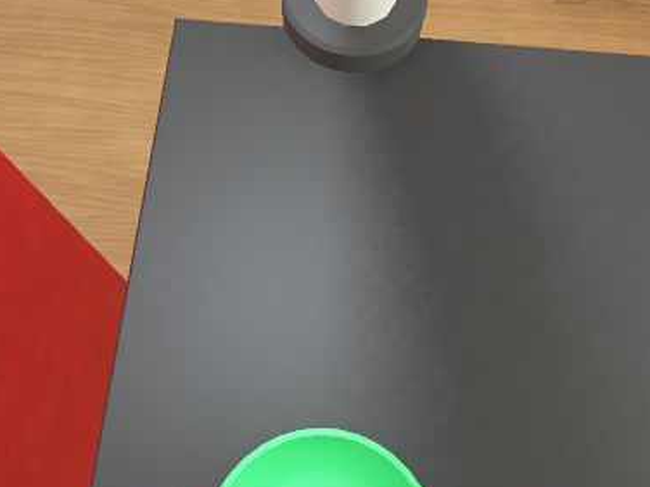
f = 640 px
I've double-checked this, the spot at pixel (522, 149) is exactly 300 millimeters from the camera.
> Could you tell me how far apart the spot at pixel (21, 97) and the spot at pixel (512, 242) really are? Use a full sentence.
The 3D distance between the spot at pixel (21, 97) and the spot at pixel (512, 242) comes to 1071 millimeters.
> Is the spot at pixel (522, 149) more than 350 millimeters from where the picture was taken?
nope
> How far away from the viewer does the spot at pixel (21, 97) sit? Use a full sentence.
The camera is separated from the spot at pixel (21, 97) by 1120 millimeters.
